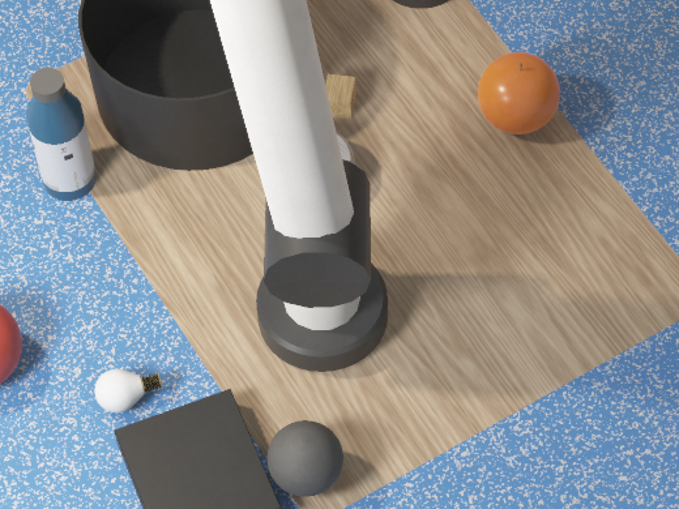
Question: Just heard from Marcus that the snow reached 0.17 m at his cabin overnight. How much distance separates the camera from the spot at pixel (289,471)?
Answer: Seen from the camera, the spot at pixel (289,471) lies at a depth of 1.86 m.

